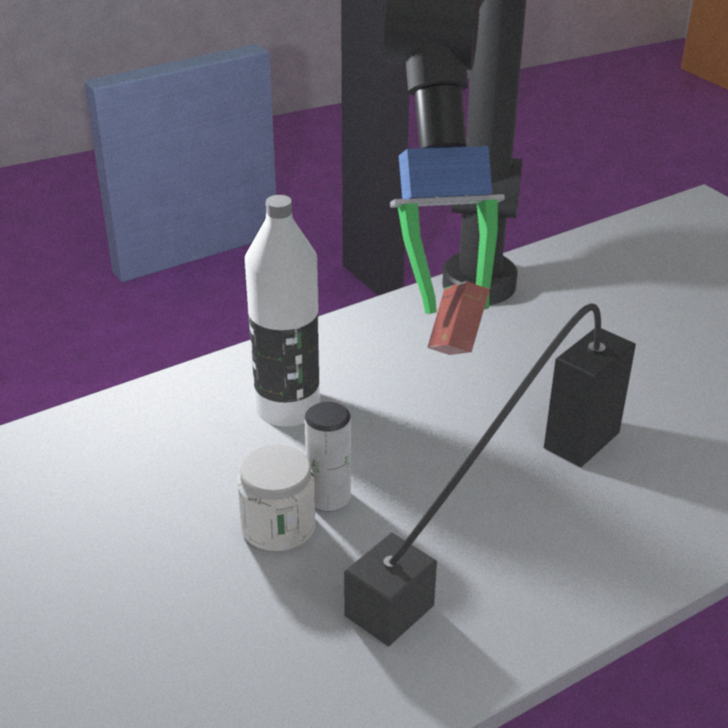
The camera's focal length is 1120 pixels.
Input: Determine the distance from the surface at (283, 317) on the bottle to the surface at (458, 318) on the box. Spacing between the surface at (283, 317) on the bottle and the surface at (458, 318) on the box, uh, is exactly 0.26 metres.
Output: 0.26 metres
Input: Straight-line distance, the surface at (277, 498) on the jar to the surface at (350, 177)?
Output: 1.75 metres
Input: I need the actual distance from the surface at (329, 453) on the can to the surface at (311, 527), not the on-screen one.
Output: I get 0.09 metres.
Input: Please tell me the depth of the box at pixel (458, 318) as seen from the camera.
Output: It's 1.18 metres away.
